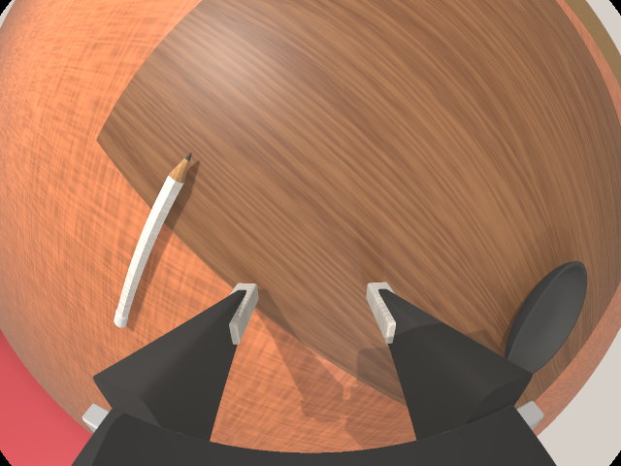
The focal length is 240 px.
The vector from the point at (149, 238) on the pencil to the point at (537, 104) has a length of 23.4 centimetres.
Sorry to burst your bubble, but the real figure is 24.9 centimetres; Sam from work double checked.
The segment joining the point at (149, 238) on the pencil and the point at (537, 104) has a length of 24.9 centimetres.
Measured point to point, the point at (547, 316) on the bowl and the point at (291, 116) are 24.3 centimetres apart.
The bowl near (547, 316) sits 11.7 centimetres from the camera.
